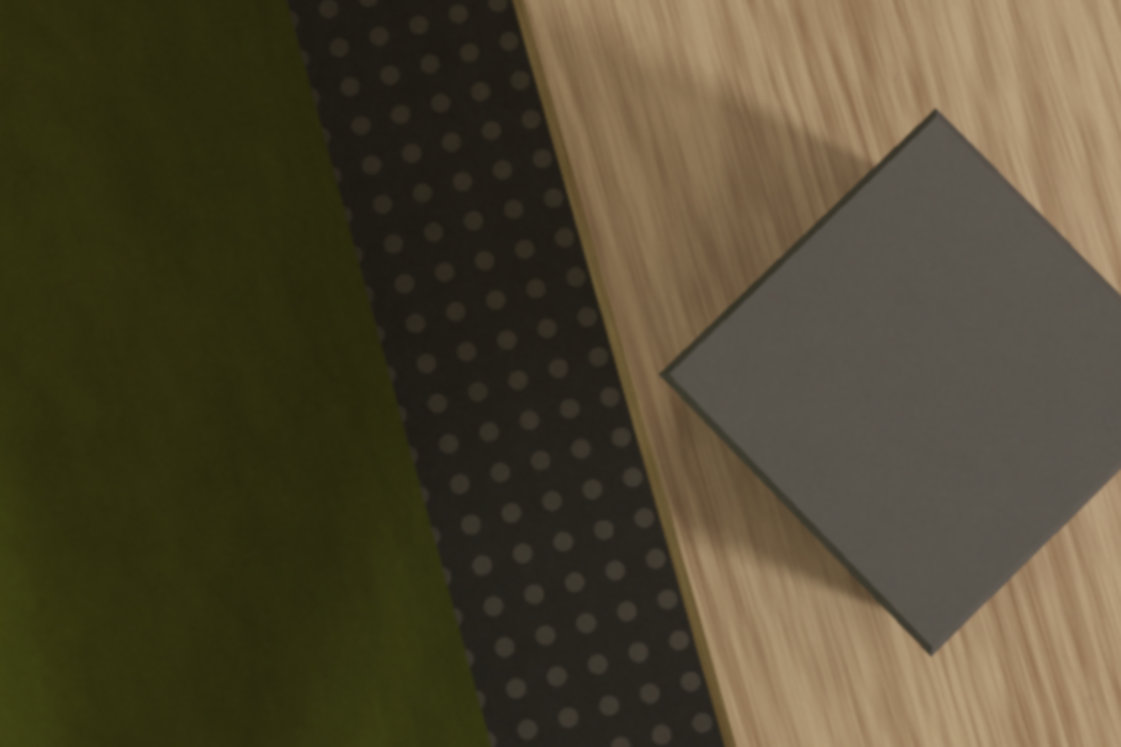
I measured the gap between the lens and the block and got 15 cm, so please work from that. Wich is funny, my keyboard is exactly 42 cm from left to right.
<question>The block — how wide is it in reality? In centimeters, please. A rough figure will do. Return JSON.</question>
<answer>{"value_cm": 4}</answer>
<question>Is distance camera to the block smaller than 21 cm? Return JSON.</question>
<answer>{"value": true}</answer>
